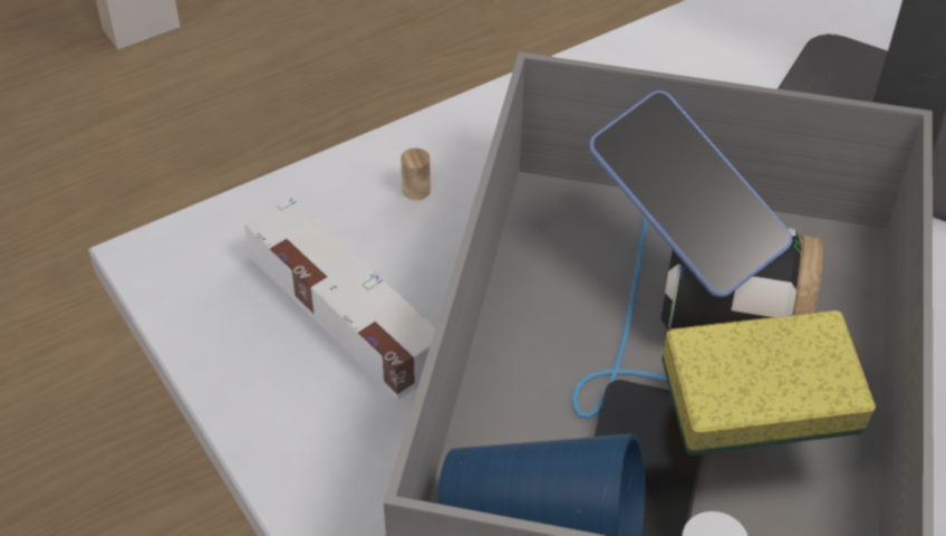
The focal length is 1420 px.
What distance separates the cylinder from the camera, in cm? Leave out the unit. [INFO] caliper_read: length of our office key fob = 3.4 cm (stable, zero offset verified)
109.3
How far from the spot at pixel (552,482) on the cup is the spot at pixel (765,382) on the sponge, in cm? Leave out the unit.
14.5
